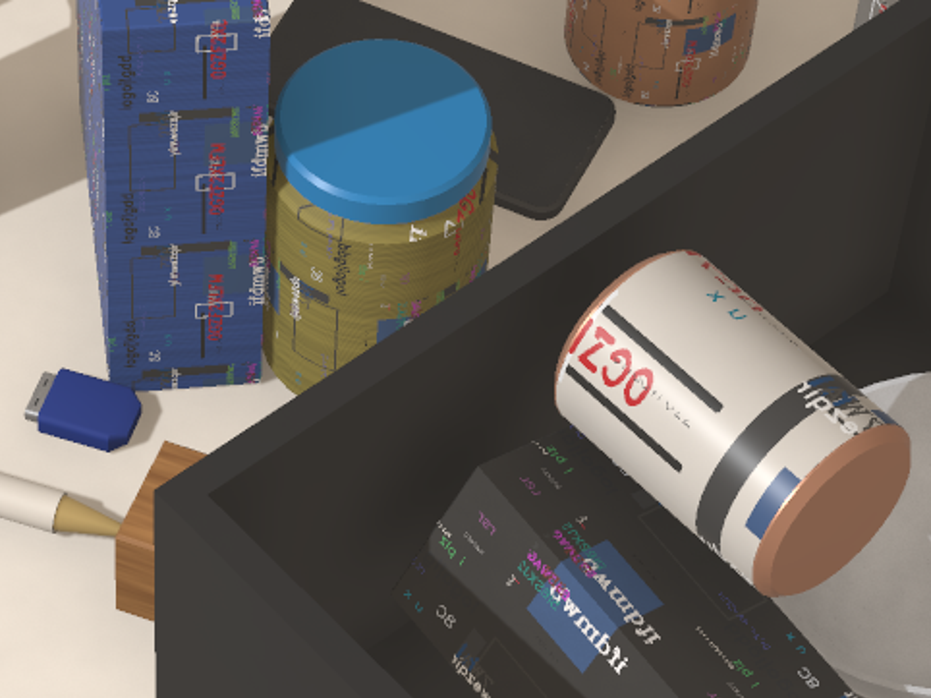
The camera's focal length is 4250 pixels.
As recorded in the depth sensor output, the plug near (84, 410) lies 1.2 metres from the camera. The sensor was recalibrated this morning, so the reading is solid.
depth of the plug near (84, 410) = 1.2 metres.
